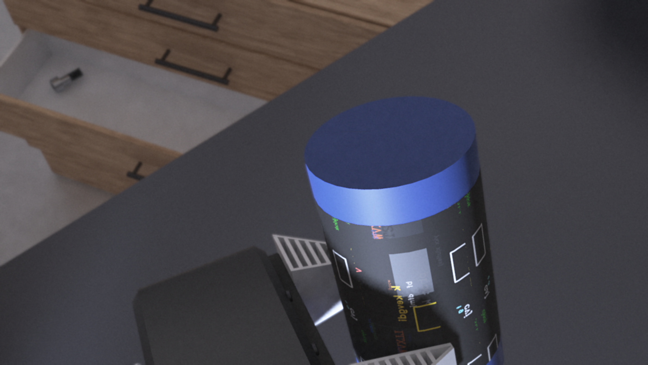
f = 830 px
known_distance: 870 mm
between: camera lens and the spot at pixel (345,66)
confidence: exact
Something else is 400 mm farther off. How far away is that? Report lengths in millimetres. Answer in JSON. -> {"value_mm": 1270}
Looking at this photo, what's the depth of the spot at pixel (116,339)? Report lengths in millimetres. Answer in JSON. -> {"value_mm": 712}
